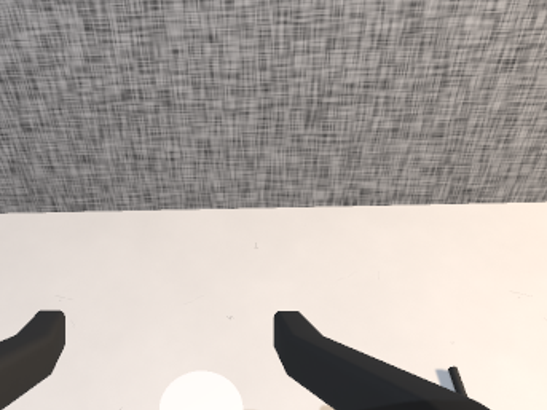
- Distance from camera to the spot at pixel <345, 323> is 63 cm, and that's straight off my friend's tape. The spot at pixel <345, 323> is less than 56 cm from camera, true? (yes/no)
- no
